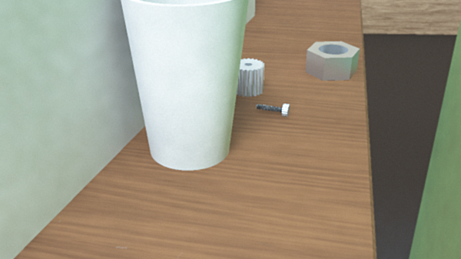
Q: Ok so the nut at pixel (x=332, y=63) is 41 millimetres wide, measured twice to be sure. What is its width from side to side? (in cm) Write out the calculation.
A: Actual span = 4.1 cm (your figure)
No estimate is needed, so the answer is 4.1 cm.
